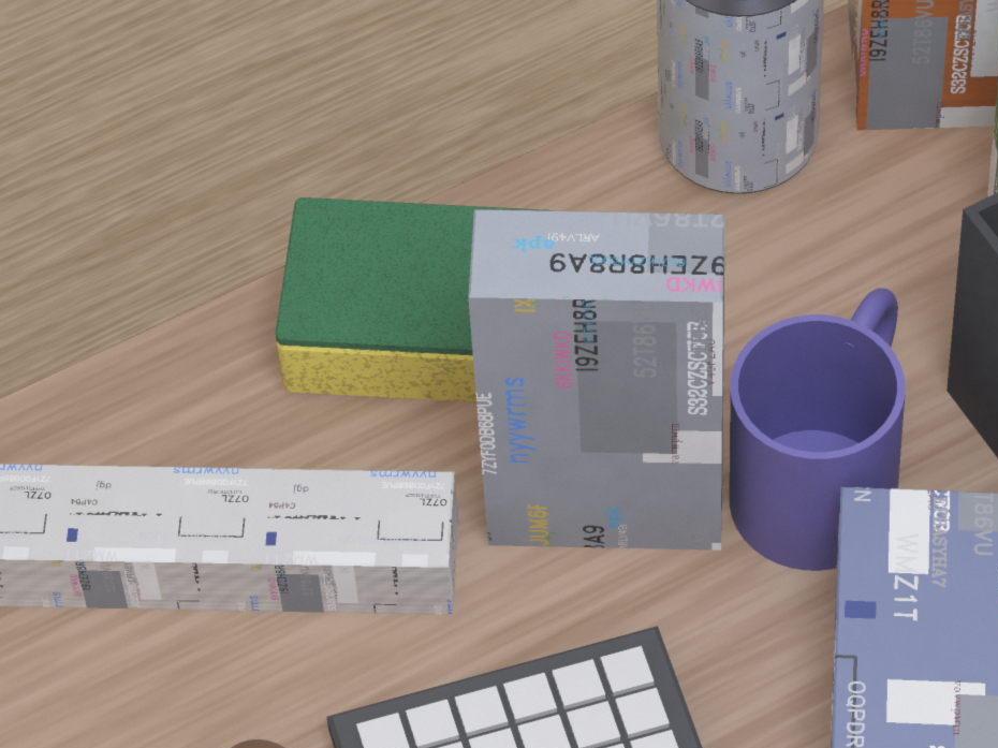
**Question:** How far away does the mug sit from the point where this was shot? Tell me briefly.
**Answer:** 5.3 feet, roughly.

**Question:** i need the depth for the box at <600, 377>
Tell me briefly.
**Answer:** About 4.9 feet.

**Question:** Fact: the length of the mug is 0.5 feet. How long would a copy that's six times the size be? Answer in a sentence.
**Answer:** That comes to 3 feet.

